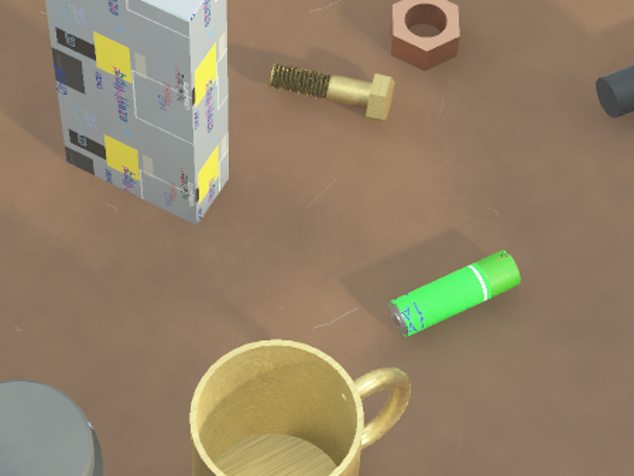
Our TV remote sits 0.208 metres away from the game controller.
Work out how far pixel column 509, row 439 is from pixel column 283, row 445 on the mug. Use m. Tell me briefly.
approx 0.118 metres
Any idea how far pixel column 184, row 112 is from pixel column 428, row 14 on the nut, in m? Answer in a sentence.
They're about 0.22 metres apart.
